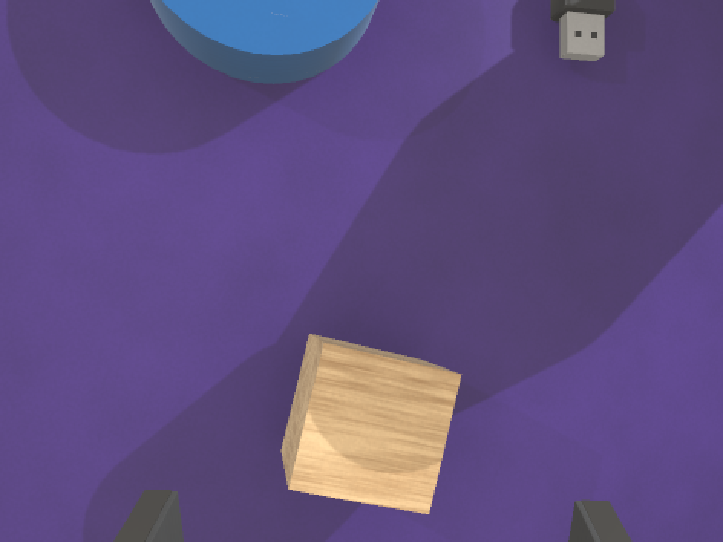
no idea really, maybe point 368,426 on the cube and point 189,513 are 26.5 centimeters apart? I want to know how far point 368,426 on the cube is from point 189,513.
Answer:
Approx. 6.1 centimeters
